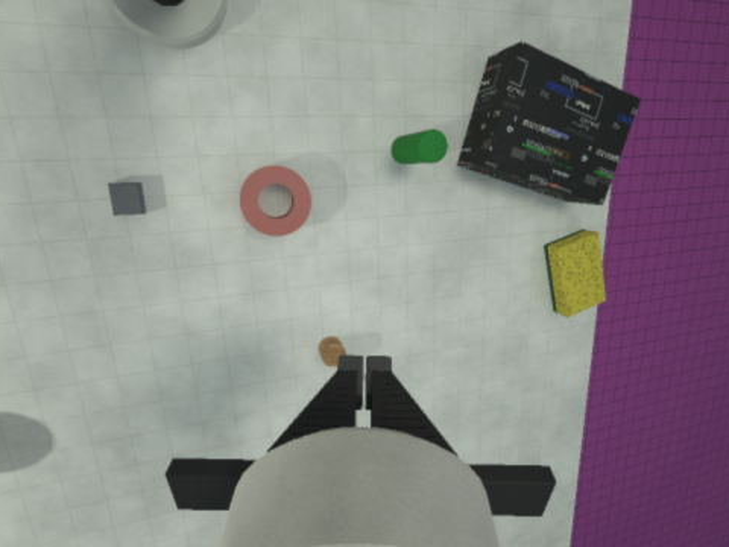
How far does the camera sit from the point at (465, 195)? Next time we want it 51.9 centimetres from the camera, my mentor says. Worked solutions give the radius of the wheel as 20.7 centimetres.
It's roughly 44.2 centimetres from the lens.
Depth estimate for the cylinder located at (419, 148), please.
I'd say 34.1 centimetres.
